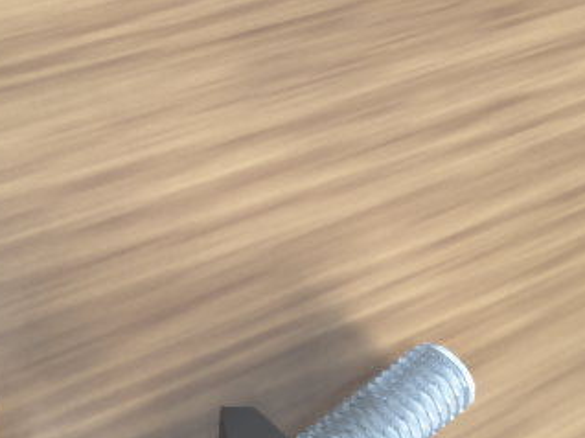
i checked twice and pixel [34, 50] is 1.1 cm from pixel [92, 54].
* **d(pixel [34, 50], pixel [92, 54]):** 1.1 cm
